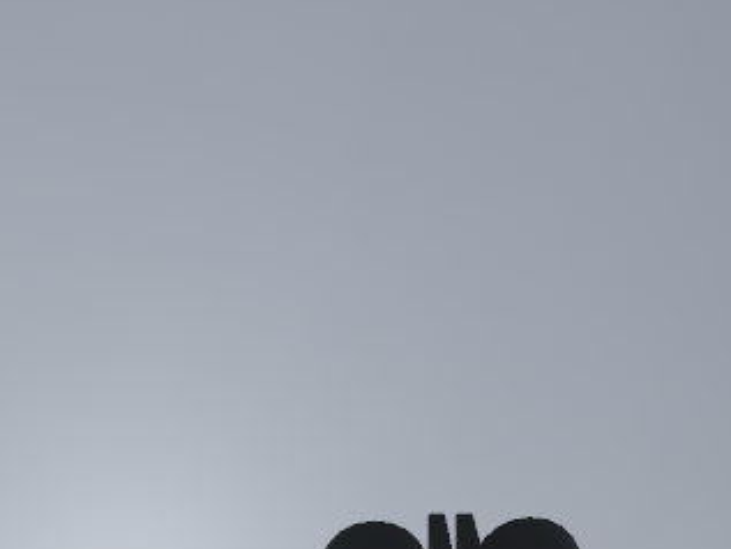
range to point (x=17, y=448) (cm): 21
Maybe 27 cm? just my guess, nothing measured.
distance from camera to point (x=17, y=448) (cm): 21
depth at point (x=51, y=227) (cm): 20
